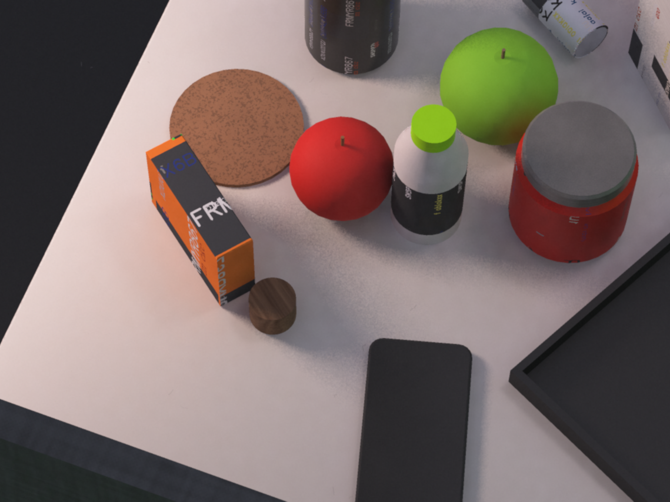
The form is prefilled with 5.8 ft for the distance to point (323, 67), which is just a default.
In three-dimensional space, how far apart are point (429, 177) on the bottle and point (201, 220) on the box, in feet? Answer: approx. 0.5 ft
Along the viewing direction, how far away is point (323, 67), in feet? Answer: approx. 5.7 ft
